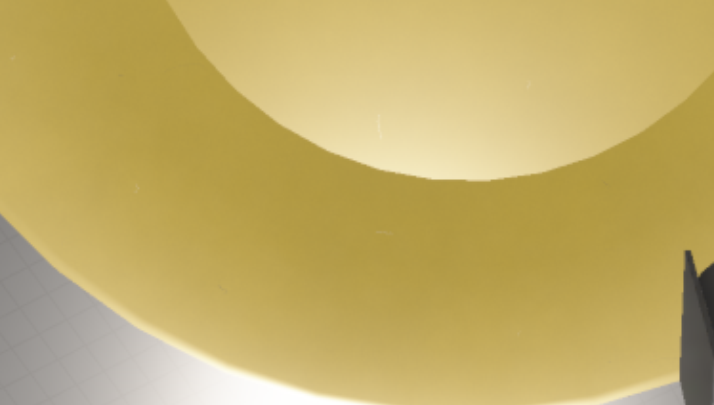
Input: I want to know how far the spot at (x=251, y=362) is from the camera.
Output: 30.9cm
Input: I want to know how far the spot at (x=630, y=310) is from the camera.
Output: 30.2cm
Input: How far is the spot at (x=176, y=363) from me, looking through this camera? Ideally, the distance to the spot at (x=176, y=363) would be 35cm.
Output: 33.5cm
